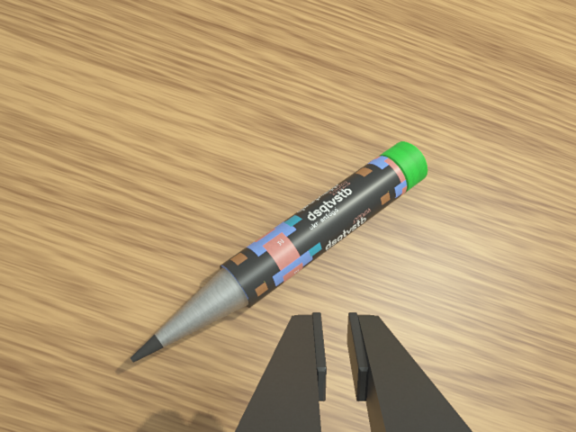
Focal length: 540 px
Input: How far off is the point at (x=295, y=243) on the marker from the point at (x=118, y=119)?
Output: Approx. 7.9 cm.
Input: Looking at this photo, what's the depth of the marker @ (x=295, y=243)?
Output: Approx. 16.7 cm.
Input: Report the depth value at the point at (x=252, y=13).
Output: Approx. 21.6 cm.
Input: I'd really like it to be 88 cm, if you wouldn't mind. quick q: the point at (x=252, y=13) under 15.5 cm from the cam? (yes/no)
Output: No.
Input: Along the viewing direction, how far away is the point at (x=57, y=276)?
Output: Approx. 16.8 cm.
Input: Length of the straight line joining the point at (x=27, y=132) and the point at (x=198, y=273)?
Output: Approx. 7.6 cm.
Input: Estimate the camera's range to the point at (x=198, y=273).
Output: Approx. 17.5 cm.
